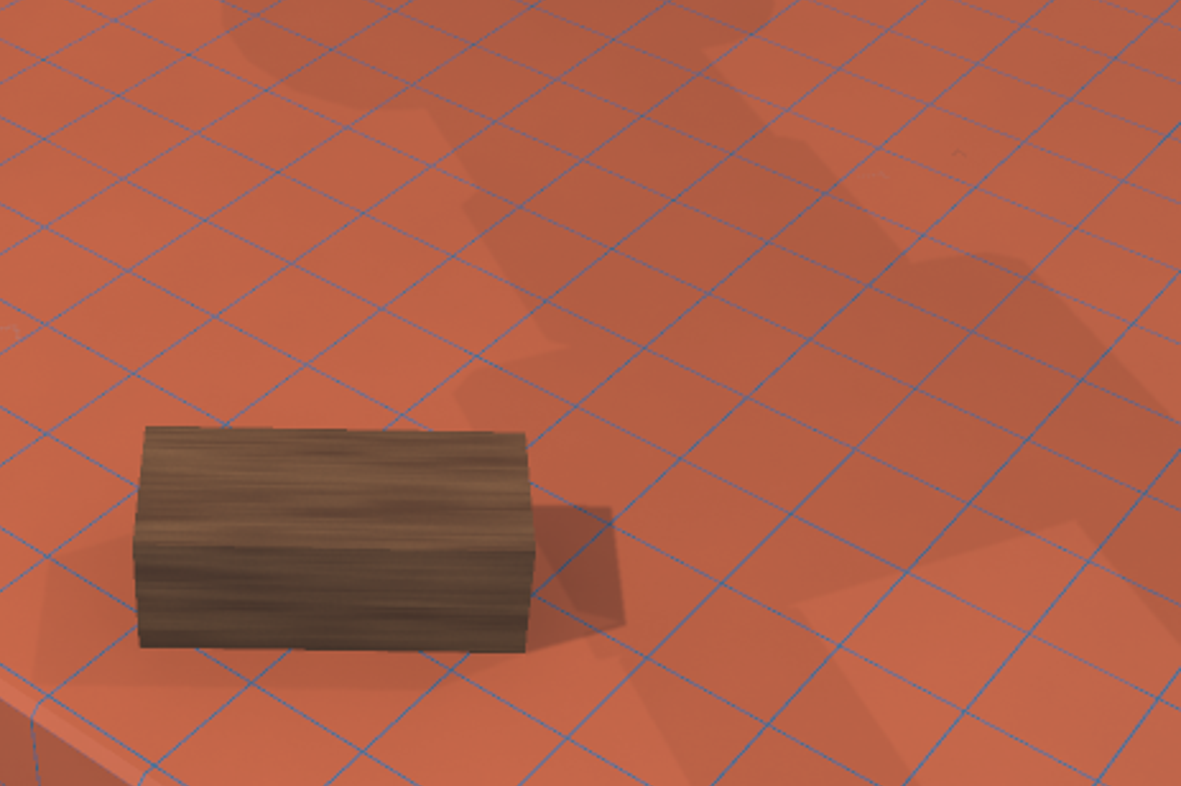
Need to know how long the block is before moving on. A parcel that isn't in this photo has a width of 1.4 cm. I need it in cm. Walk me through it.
Depth: about 35.5 cm
Opposite edges: (133, 536), (534, 543)
Apparent size = sqrt((534 - 133)^2 + (543 - 536)^2) = 401 px
Focal length: about 2180 px
True size = depth * apparent size / focal length = 35.5 * 401 / 2180 = 6.5 cm
